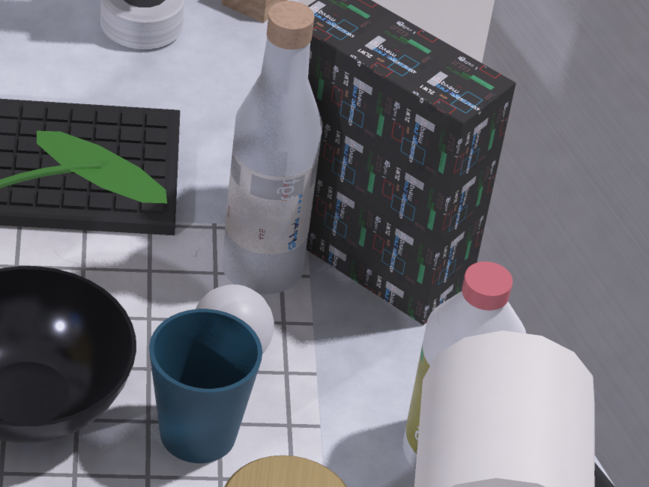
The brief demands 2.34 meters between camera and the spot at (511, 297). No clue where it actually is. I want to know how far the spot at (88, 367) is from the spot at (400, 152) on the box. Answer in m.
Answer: approx. 0.26 meters
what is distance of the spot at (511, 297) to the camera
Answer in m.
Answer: approx. 2.09 meters
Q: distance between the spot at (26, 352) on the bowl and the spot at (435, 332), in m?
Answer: approx. 0.3 meters
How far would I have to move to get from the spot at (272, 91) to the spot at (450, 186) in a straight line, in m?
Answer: approx. 0.14 meters
